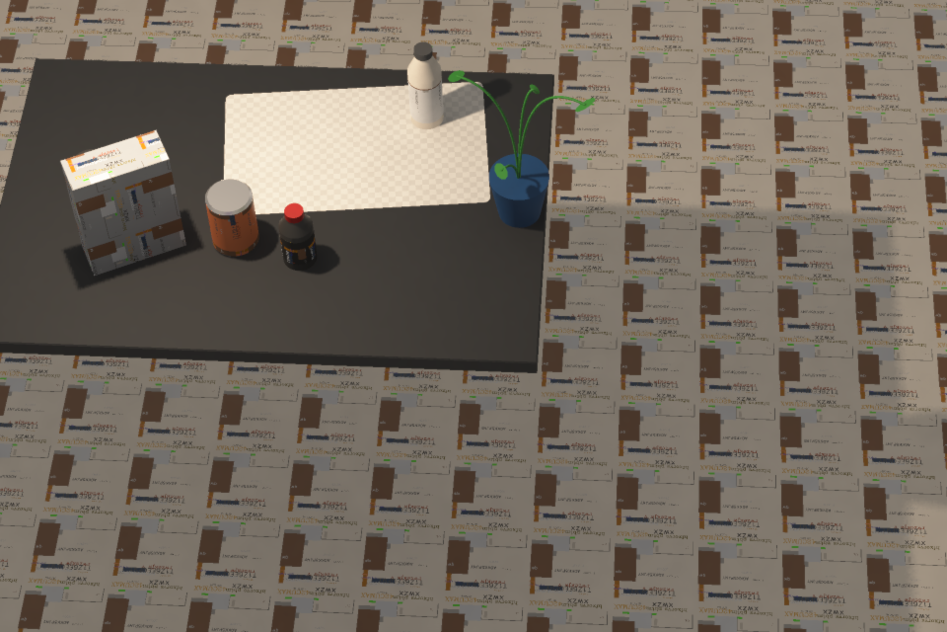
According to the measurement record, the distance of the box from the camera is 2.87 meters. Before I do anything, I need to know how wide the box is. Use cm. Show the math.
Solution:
Depth = 287.0 cm (given)
Edges: (75, 218), (174, 187)
Size in the image = sqrt((174 - 75)**2 + (218 - 187)**2) = 104 px
Focal length ~ 2300 px
True size = depth * size in the image / focal length = 287.0 * 104 / 2300 = 13.0 cm
